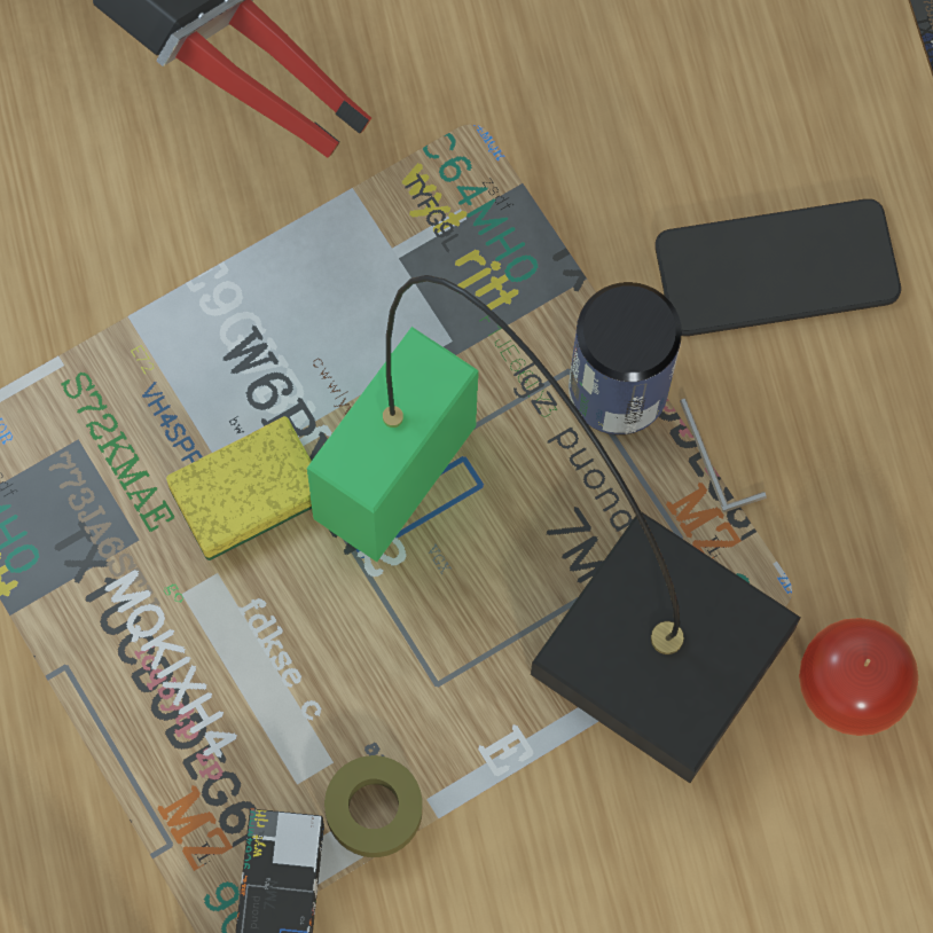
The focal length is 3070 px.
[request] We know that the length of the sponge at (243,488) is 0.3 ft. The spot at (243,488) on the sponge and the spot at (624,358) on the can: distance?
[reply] It comes to 0.9 ft.
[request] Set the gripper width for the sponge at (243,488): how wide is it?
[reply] 0.2 ft
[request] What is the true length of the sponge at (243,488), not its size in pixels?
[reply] It's 0.3 ft long.
